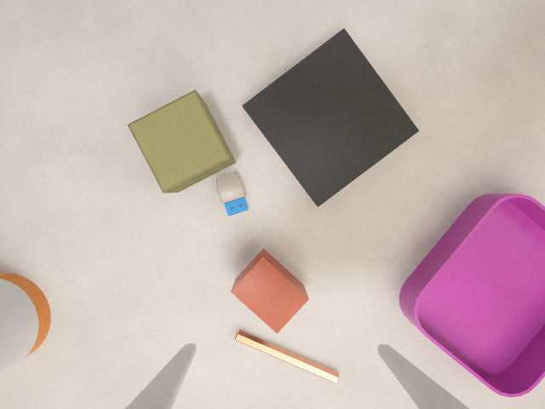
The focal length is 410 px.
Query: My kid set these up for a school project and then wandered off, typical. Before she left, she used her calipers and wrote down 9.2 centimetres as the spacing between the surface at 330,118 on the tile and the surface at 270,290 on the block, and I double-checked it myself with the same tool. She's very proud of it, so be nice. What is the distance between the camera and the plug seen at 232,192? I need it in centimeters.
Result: 20.9
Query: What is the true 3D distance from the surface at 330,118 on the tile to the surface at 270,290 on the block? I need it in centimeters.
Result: 9.2
